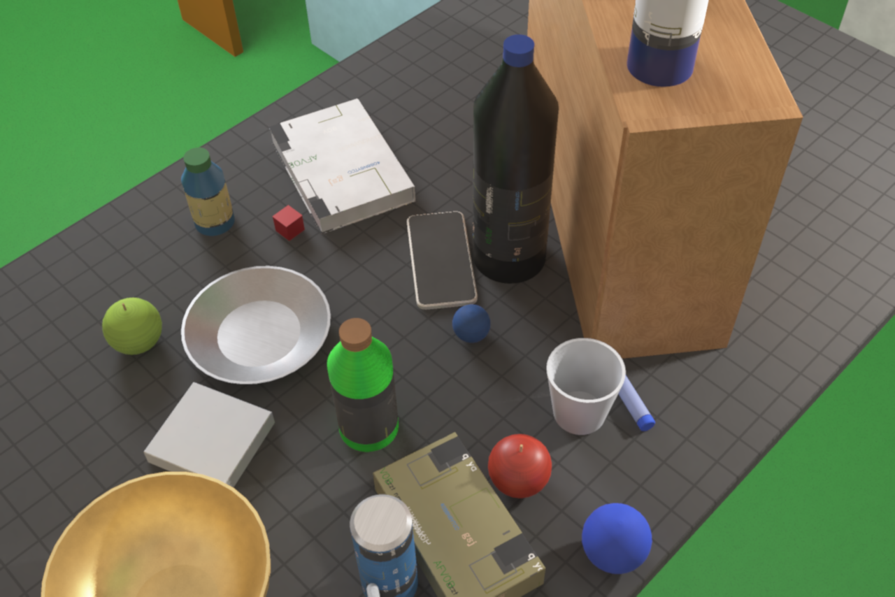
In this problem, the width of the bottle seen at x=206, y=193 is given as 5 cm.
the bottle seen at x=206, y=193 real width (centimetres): 5
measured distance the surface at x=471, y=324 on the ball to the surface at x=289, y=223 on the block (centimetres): 28
